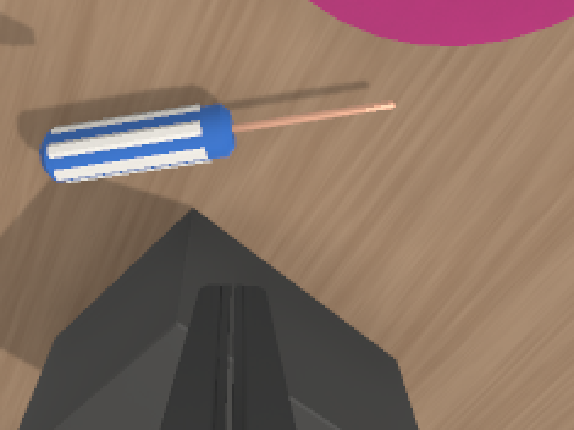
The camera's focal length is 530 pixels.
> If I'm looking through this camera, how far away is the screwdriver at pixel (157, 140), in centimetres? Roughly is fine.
18
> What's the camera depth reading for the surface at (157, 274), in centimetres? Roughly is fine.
20
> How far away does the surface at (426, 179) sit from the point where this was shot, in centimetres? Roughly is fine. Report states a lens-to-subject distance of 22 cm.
22
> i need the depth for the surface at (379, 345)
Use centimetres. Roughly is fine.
27
